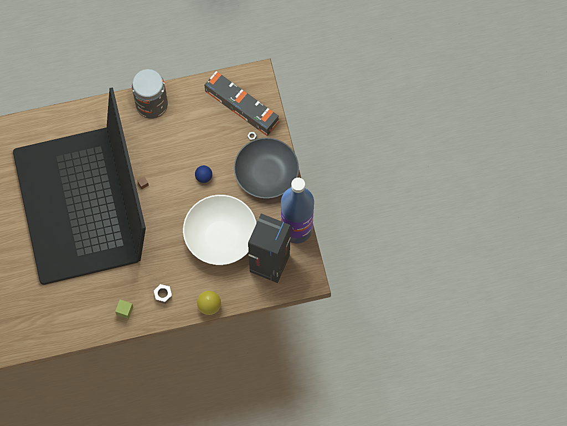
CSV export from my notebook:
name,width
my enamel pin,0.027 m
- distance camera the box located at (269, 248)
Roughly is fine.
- 3.4 m
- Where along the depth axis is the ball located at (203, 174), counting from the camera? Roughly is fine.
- 3.6 m
